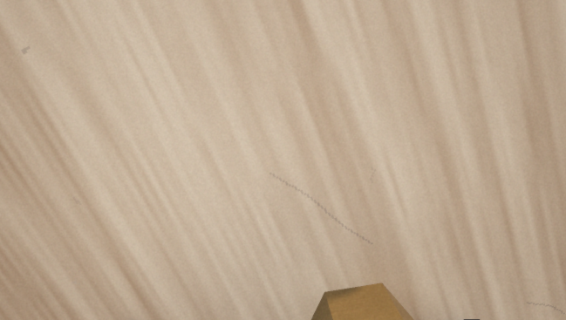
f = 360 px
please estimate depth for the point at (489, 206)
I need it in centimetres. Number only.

8.9

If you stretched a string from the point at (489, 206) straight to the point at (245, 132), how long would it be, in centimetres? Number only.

6.1

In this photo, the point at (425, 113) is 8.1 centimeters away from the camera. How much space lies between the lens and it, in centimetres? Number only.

8.1

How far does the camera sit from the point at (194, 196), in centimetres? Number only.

8.2

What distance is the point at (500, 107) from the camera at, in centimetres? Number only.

8.2

